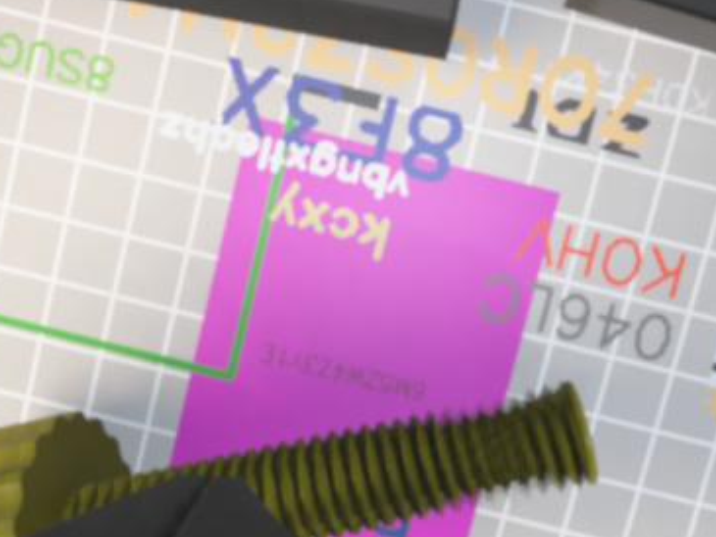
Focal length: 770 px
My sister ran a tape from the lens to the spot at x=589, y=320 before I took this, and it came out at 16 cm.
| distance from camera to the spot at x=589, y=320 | 16 cm |
